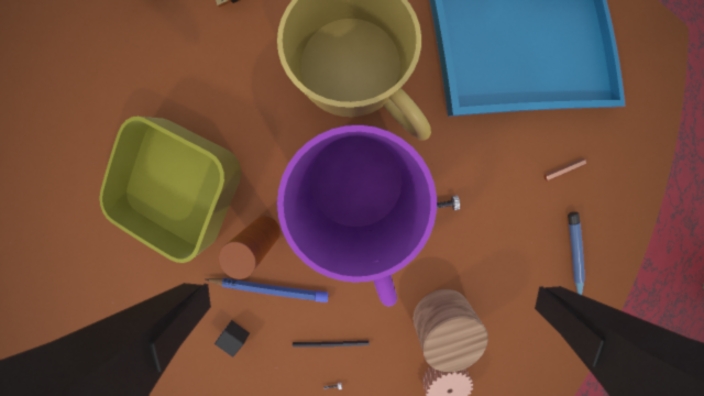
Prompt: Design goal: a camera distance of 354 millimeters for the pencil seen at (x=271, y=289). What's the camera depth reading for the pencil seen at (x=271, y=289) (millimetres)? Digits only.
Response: 288

